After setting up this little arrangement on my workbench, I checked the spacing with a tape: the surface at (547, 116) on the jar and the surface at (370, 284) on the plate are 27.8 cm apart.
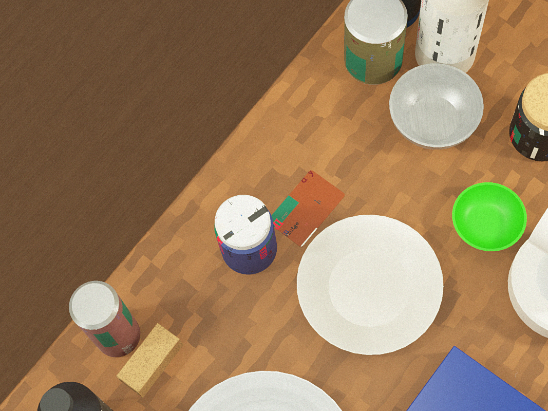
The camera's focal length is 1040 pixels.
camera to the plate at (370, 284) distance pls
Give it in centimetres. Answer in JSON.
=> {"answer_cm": 121.5}
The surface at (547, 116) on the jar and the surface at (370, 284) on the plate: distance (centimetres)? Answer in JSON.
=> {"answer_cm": 27.8}
